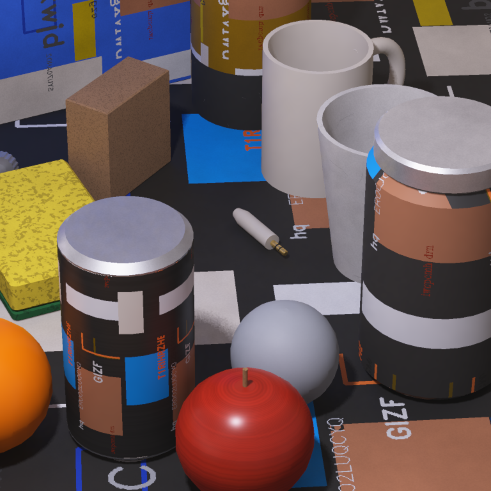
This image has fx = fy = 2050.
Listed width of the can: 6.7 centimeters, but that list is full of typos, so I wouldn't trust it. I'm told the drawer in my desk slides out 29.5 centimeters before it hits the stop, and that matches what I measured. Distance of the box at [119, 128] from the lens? 120.8 centimeters
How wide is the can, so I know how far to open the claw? 6.5 centimeters
